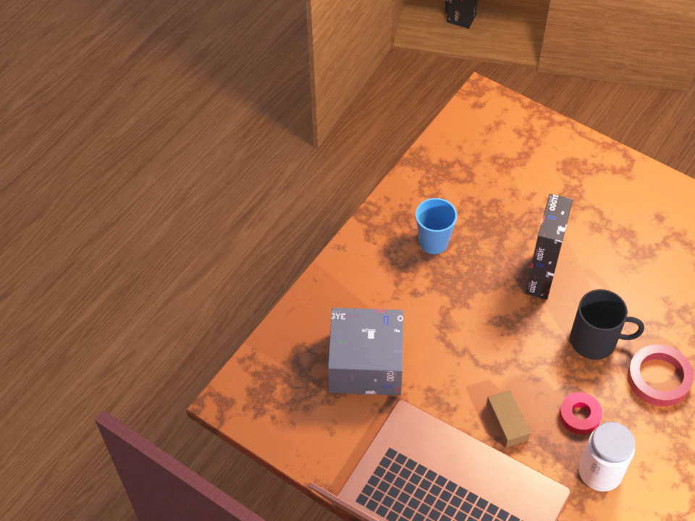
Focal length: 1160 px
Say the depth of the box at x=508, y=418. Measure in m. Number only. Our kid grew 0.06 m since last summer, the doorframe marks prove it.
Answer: 1.95
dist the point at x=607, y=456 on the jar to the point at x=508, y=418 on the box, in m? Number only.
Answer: 0.2
